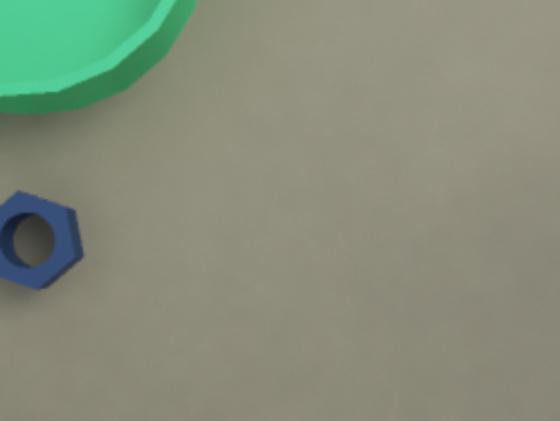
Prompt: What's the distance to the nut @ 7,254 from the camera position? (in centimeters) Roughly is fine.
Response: 21 cm

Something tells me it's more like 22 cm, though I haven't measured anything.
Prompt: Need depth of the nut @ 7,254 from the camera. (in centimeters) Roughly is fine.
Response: 21 cm

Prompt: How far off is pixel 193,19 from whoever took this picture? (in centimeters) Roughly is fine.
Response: 23 cm

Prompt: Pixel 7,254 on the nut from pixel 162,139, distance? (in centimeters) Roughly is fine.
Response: 6 cm

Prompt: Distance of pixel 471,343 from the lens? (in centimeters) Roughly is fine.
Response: 23 cm

